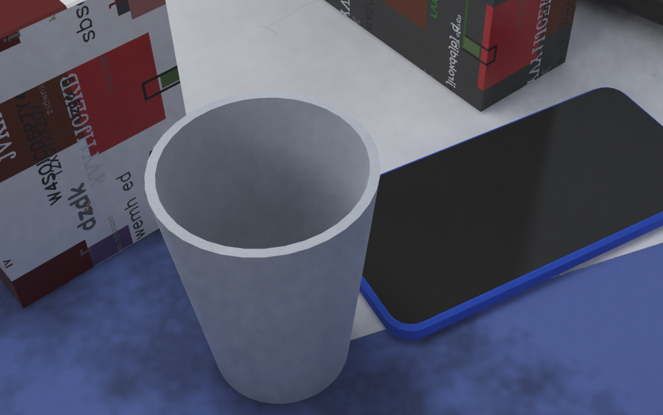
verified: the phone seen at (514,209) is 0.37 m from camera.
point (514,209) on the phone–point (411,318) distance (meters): 0.07
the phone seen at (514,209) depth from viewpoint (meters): 0.37
